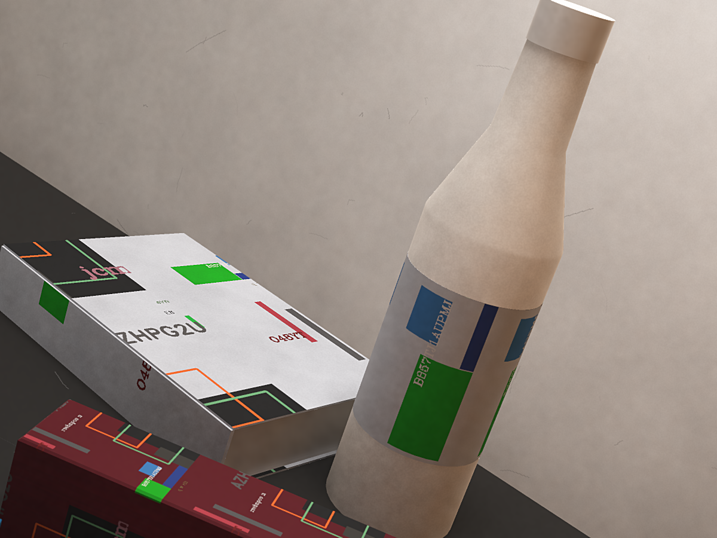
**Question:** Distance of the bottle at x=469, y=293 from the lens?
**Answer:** around 444mm

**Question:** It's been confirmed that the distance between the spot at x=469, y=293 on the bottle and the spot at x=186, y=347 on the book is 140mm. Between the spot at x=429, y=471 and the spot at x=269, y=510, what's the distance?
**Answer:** around 101mm

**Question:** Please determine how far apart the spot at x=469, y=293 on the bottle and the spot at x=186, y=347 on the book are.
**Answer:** 140mm

